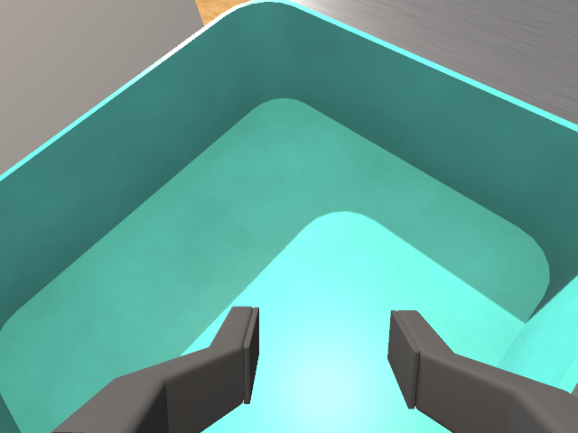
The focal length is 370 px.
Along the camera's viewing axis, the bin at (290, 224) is 8.4 inches out.
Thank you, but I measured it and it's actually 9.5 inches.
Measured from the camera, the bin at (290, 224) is 9.5 inches away.
